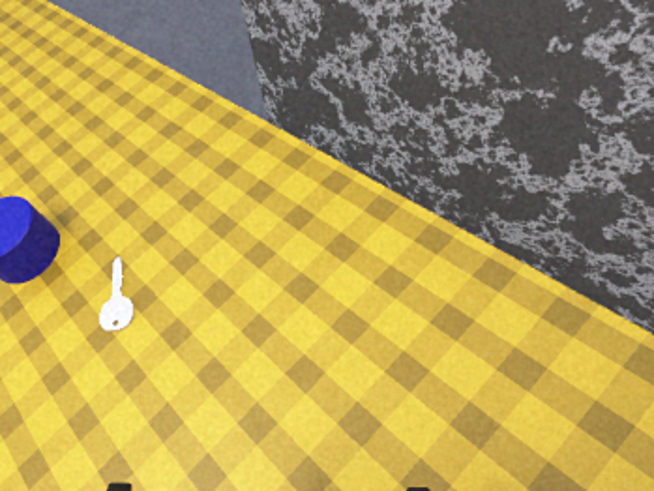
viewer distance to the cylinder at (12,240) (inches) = 8.6
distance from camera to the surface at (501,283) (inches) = 8.9
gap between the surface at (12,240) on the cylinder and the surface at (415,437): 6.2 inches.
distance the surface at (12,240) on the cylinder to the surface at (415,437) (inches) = 6.2
